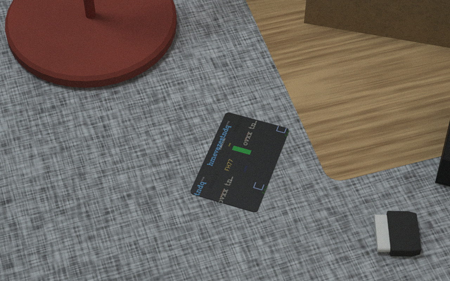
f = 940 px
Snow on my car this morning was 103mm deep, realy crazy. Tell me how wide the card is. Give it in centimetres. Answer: 5.4 centimetres
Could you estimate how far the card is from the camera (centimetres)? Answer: 73.3 centimetres
